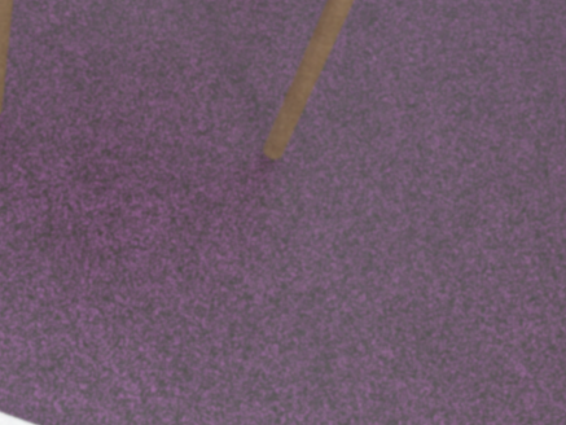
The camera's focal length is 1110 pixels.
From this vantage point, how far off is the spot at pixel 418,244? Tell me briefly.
4.9 feet.

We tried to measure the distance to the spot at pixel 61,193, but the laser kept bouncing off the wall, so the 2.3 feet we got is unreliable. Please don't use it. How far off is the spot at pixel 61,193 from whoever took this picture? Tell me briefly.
4.5 feet from the camera.

